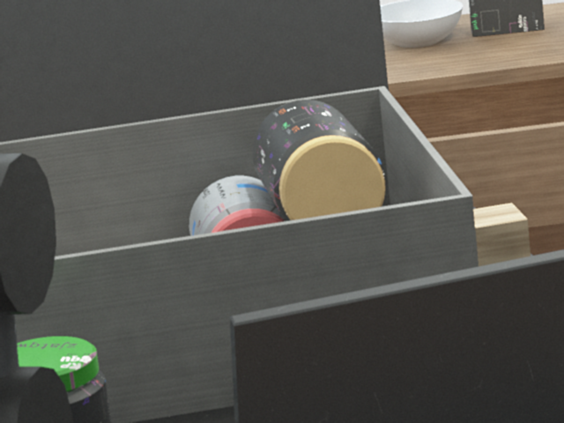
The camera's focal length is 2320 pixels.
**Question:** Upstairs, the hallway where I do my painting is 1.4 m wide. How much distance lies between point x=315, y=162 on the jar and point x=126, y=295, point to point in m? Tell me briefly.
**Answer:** Close to 0.184 m.

